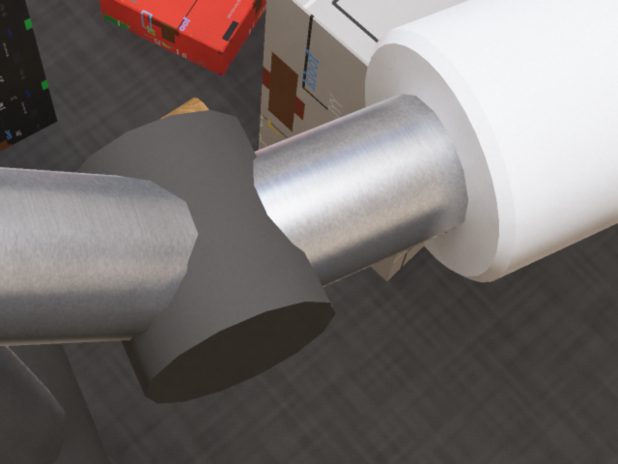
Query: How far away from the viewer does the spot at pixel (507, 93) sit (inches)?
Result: 12
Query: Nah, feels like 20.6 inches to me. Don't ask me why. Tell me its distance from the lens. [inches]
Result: 12
